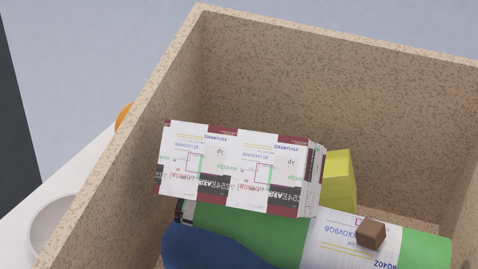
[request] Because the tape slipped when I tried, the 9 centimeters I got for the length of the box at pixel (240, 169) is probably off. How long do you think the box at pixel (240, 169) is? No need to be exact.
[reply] 13 centimeters.
